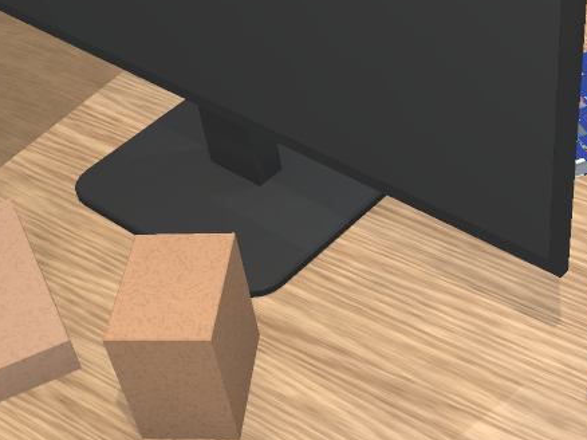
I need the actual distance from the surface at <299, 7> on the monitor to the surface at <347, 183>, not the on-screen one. The distance is about 0.199 metres.
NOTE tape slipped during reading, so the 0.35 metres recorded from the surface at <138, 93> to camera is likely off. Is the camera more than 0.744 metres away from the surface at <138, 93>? yes
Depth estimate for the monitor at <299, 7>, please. Looks like 0.668 metres.
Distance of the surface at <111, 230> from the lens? I'd estimate 0.848 metres.
